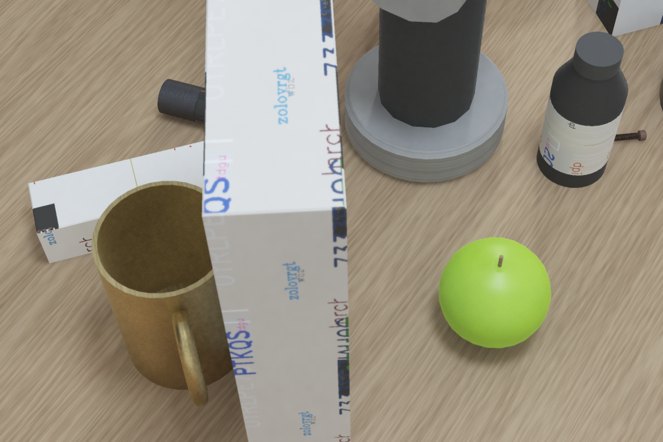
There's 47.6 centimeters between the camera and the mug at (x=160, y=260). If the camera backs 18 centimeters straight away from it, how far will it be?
65.6 centimeters
